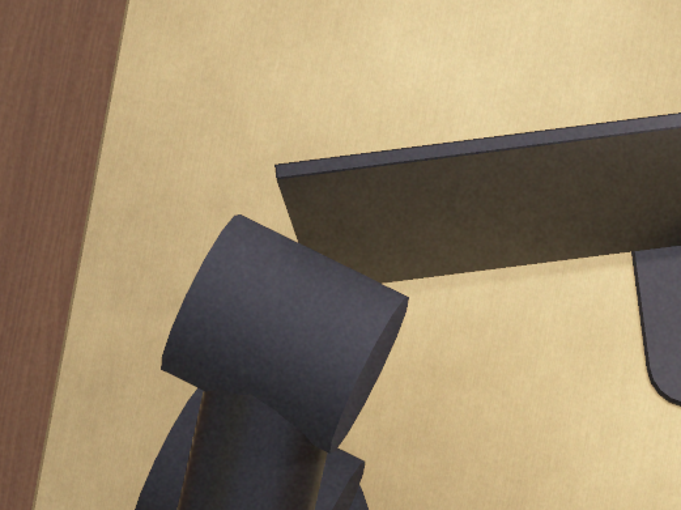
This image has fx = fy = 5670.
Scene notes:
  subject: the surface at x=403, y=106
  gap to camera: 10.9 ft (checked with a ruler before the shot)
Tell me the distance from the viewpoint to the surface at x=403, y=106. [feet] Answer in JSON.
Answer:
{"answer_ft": 10.9}
